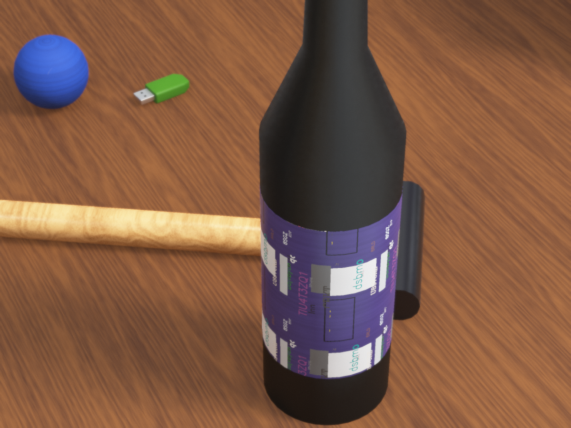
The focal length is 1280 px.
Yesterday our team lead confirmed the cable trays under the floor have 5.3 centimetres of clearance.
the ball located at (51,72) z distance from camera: 95 centimetres
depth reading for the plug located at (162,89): 99 centimetres
